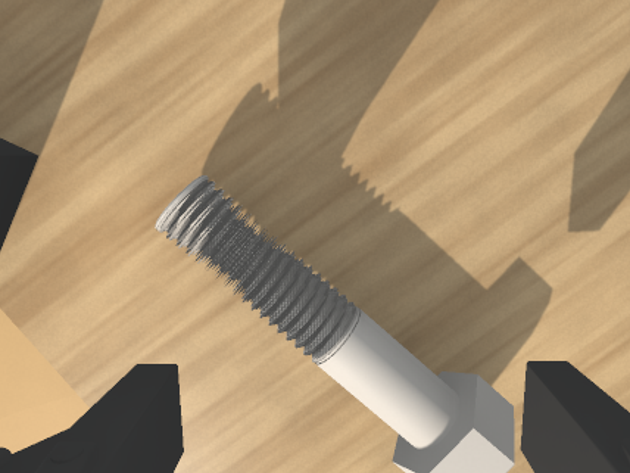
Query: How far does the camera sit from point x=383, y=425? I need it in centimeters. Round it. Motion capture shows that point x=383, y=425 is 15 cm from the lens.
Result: 15 cm
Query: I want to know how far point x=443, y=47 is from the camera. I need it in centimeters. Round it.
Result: approx. 13 cm
